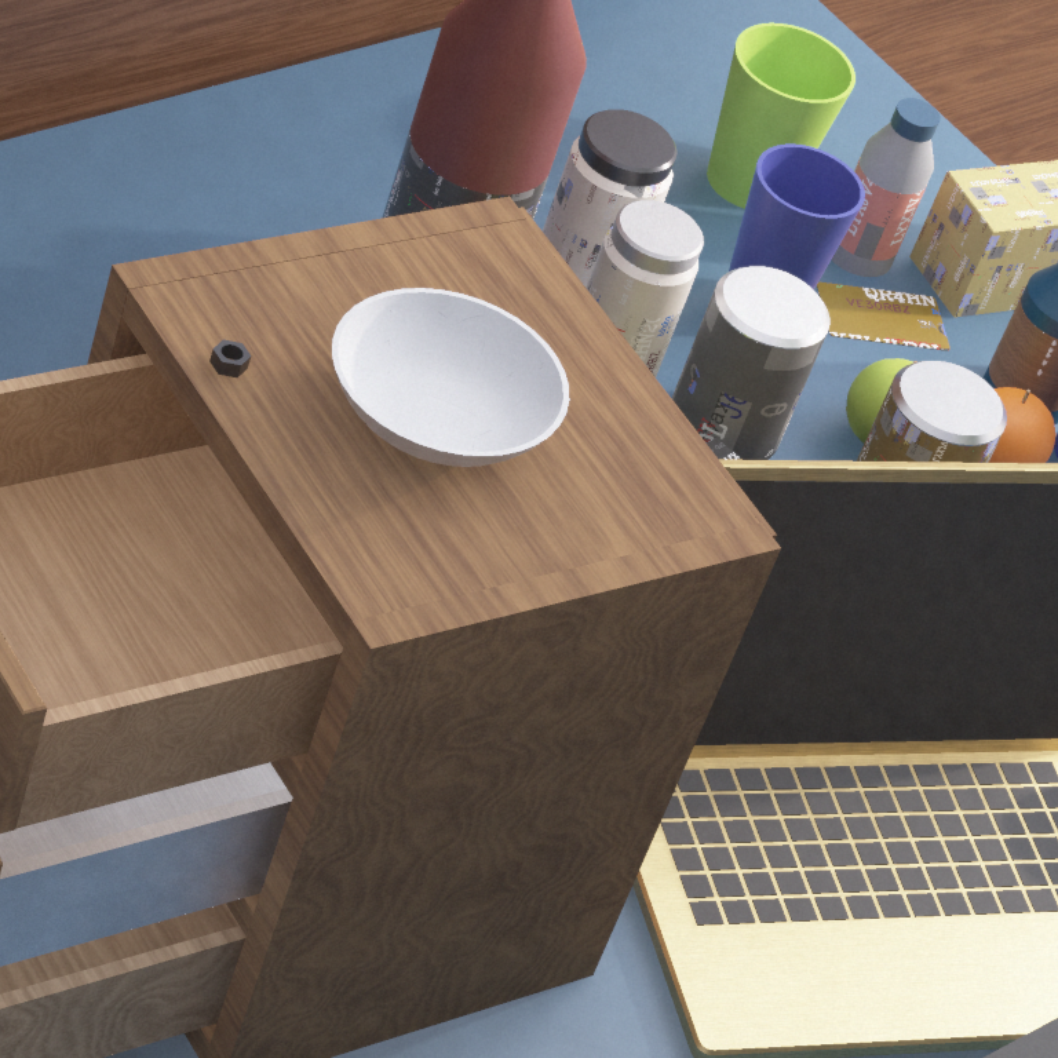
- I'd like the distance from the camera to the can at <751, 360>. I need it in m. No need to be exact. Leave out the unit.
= 2.2
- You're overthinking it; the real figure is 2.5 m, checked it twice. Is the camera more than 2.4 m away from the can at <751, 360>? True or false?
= true
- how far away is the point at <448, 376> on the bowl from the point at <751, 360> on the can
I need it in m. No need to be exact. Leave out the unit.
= 0.6
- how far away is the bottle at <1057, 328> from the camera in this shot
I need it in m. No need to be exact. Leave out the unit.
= 2.6
